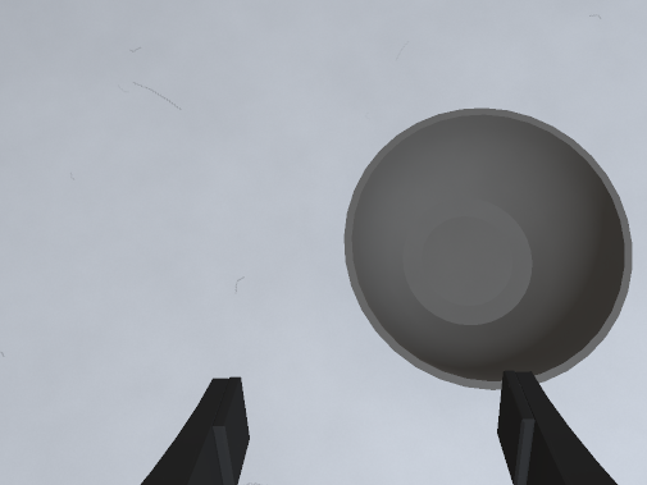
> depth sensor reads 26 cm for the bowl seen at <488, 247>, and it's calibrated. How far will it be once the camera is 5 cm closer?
21 cm
